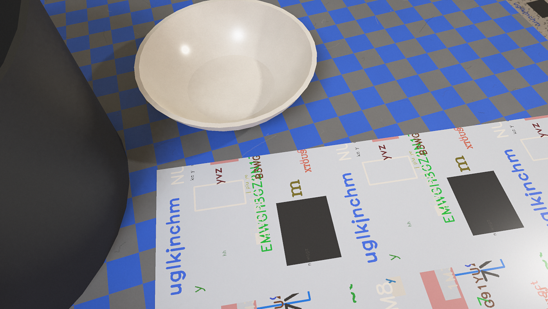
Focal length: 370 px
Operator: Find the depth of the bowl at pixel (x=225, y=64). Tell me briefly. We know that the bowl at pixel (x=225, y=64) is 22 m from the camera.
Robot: About 0.276 m, going by the photo. Is 22 m a typo?
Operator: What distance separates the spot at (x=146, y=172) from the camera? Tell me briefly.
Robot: I'd estimate 0.232 m.
